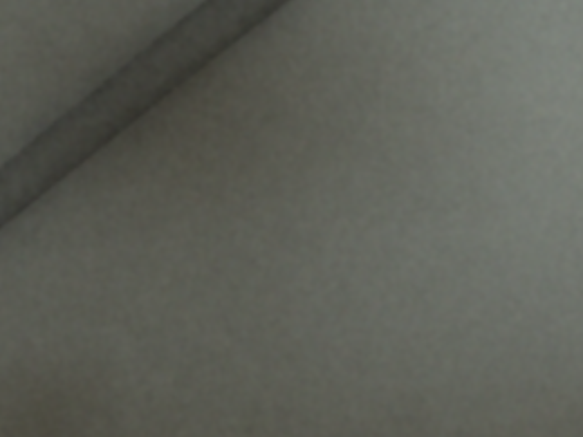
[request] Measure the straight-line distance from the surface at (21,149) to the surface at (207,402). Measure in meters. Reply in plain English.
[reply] Straight-line distance, the surface at (21,149) to the surface at (207,402): 0.049 m.
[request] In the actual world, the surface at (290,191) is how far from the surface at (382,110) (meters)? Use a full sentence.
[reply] Between the surface at (290,191) and the surface at (382,110), the distance is 0.019 m.
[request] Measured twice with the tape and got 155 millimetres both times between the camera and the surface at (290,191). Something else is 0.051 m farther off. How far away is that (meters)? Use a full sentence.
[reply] That comes to 0.206 m.
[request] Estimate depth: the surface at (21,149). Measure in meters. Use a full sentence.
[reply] Measured from the camera, the surface at (21,149) is 0.162 m away.
